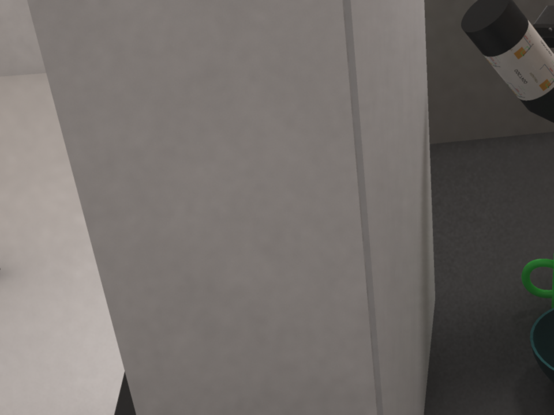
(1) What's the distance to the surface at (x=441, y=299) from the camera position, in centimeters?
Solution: 115.1
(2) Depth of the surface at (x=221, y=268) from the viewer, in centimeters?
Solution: 58
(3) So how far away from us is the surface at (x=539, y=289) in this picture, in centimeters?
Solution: 110.3
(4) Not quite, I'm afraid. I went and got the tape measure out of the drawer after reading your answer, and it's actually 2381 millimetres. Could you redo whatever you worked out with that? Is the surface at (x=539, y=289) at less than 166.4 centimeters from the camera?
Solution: No
